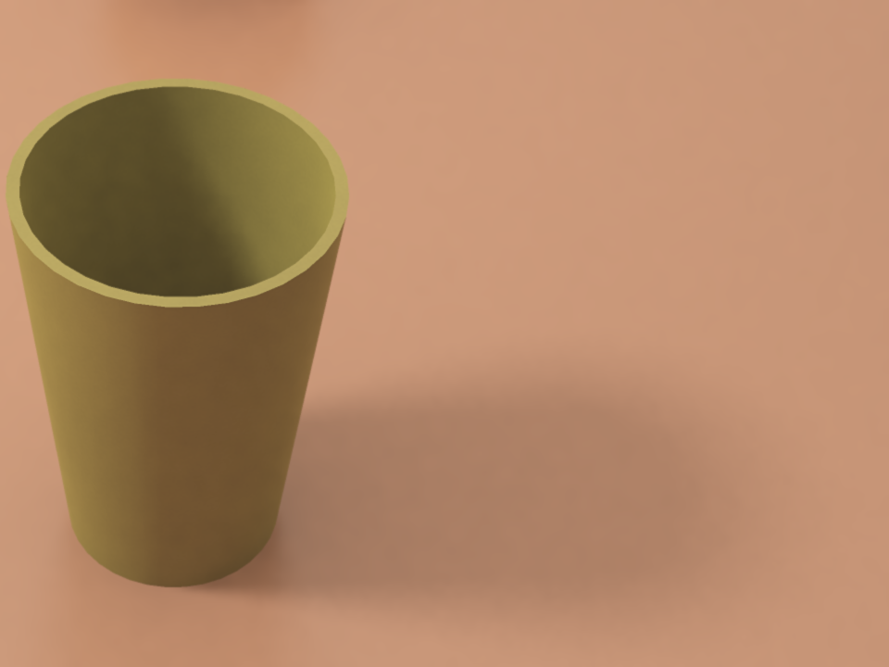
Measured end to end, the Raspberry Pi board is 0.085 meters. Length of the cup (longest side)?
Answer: 0.123 meters.
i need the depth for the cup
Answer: 0.505 meters.
